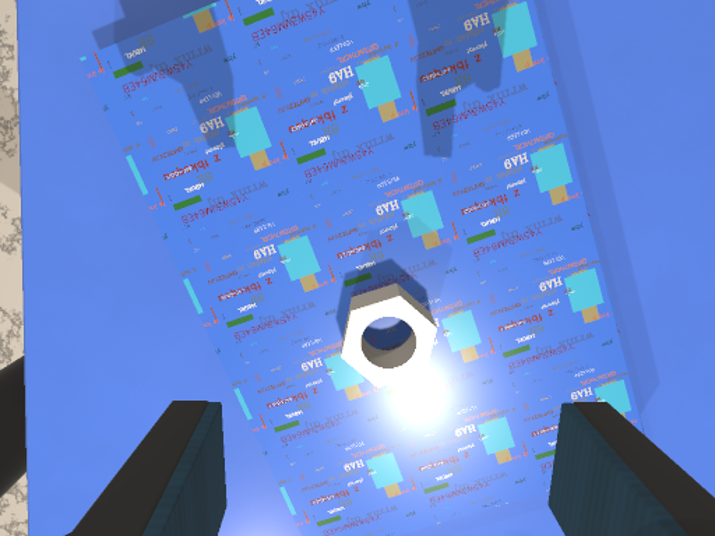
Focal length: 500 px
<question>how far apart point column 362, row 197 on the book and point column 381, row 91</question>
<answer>1.5 inches</answer>
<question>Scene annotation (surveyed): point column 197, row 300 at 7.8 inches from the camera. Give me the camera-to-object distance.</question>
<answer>7.8 inches</answer>
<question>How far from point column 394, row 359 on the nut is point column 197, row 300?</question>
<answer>3.2 inches</answer>
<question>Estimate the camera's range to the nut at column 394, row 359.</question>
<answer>7.6 inches</answer>
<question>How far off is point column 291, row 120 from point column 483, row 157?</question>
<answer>2.8 inches</answer>
